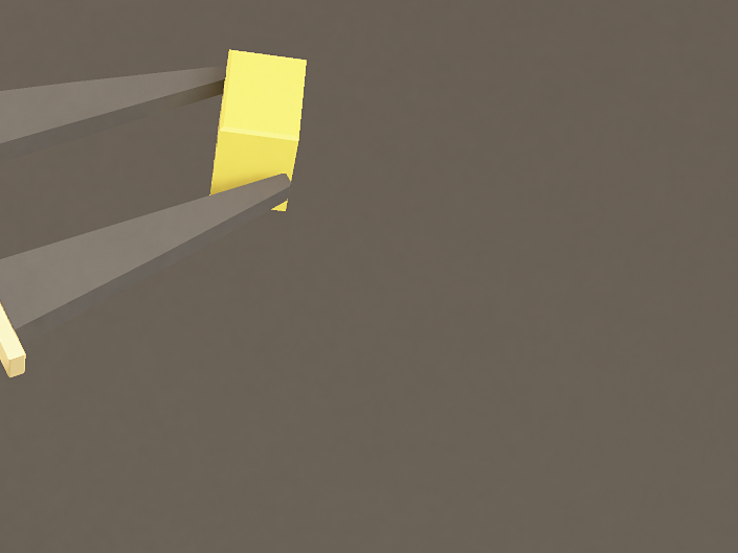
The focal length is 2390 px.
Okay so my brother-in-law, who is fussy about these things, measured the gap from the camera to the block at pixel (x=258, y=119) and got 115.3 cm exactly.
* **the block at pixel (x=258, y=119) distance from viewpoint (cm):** 115.3
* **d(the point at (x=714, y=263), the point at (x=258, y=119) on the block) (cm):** 210.8
